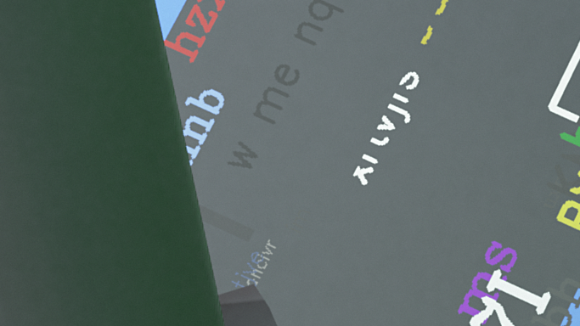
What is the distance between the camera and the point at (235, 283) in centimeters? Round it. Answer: 74 centimetres.
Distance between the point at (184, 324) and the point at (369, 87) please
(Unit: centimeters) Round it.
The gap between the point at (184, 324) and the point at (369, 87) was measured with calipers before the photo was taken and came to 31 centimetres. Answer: 31 centimetres.
